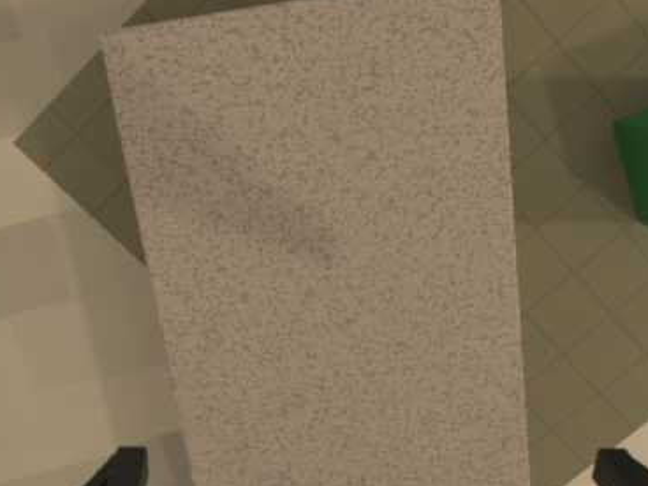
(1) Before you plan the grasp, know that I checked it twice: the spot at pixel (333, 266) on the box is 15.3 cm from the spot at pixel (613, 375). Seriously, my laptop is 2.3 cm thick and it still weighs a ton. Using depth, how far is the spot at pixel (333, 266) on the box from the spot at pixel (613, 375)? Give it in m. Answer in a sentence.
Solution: It comes to 0.153 meters.
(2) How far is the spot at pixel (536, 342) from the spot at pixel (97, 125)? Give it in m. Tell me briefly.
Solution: Straight line: 0.206 meters.
